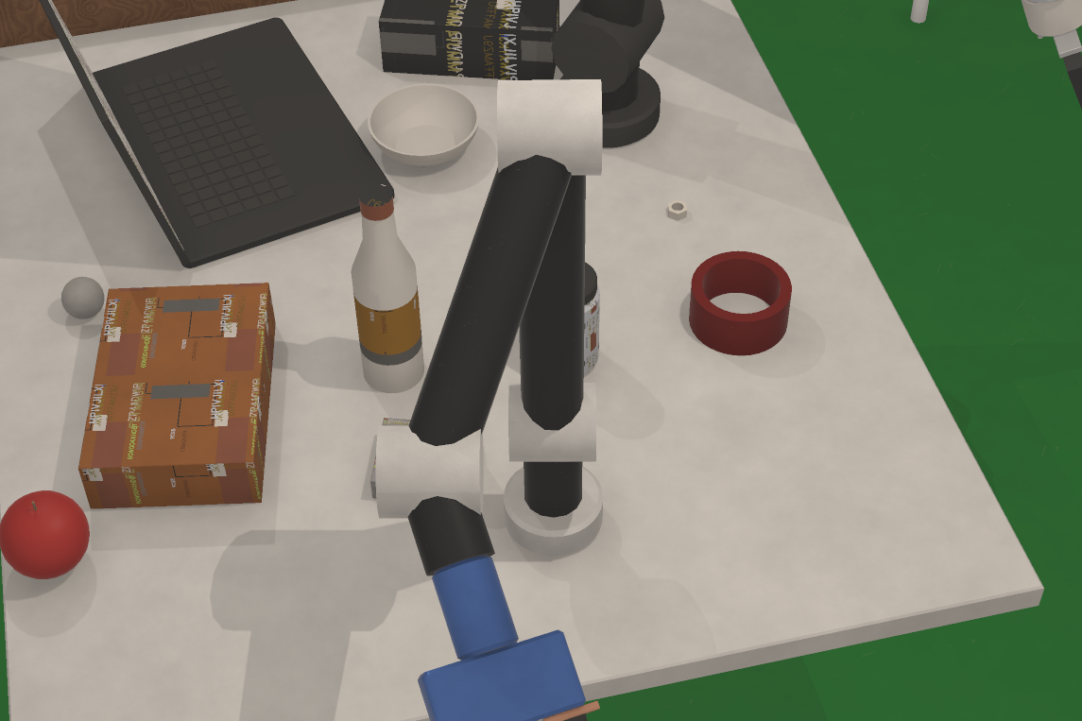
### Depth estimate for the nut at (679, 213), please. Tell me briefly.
In camera coordinates, the nut at (679, 213) has a depth of 1.92 metres.

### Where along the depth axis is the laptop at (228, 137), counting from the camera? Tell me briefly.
The distance between the lens and the laptop at (228, 137) is 2.02 metres.

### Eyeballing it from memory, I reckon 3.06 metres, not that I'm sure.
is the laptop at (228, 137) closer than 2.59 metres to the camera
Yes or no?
yes

